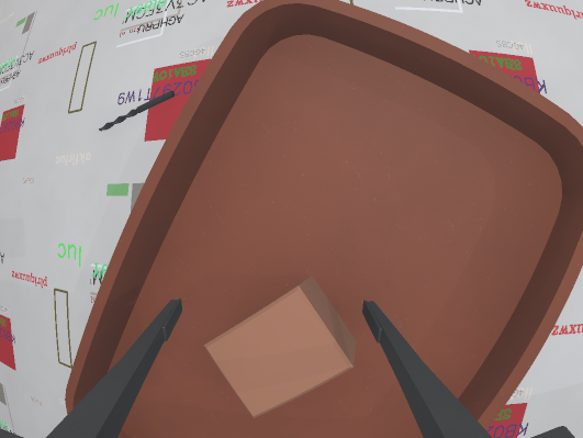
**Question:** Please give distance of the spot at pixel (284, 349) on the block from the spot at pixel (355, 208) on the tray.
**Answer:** Around 7 cm.

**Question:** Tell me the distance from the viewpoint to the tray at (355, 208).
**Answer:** Looks like 16 cm.

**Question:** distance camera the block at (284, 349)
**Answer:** 12 cm or so.

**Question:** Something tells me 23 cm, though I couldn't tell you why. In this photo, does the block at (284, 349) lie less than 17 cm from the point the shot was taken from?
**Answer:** Yes.

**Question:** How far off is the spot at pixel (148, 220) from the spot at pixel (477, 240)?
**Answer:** Straight line: 16 cm.

